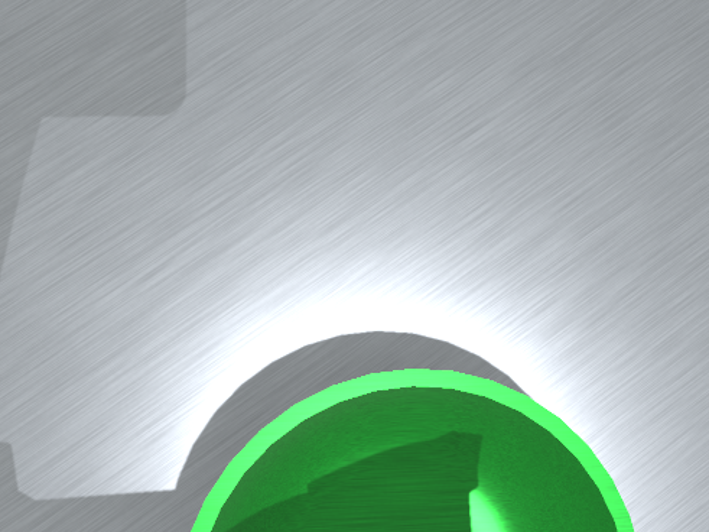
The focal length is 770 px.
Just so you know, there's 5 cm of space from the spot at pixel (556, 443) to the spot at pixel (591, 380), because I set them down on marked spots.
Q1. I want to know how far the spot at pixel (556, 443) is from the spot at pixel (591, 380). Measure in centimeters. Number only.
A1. 5

